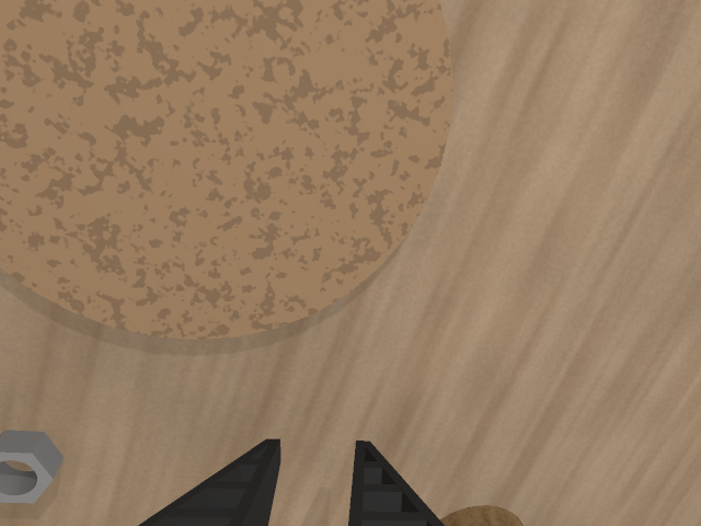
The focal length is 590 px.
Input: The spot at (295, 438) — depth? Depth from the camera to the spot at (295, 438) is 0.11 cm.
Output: 0.11 cm can't be right. It looks like about 13.4 cm.
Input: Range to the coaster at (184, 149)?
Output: 10.2 cm
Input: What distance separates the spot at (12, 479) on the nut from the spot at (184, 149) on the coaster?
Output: 8 cm
